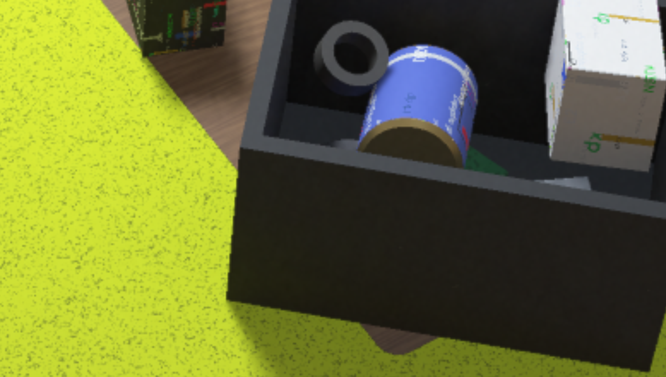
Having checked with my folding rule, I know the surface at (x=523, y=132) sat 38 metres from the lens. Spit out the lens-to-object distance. 38 metres can't be right. It looks like about 2.34 metres.
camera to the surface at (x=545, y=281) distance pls 2.17 metres.
